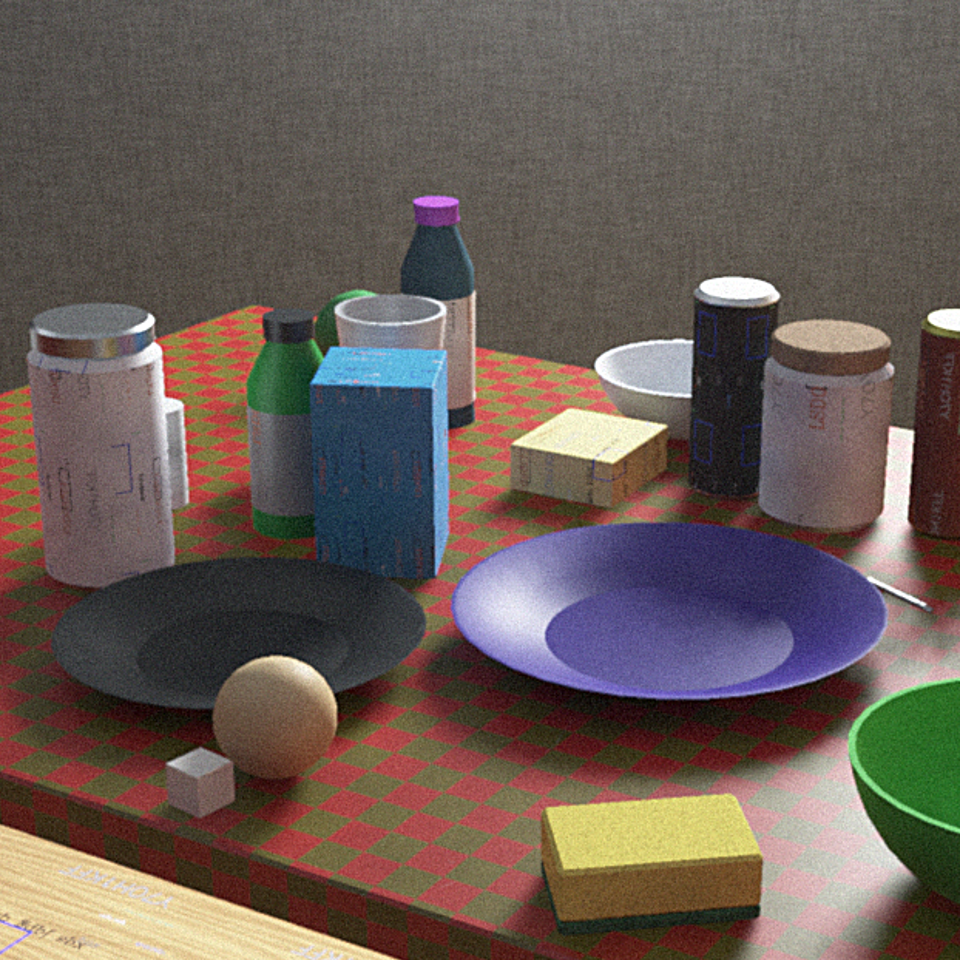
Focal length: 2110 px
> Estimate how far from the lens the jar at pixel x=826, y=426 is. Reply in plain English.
127.2 cm or so.
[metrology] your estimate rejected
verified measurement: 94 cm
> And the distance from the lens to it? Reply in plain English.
94 cm from the camera.
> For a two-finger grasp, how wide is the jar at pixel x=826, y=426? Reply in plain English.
5.7 cm
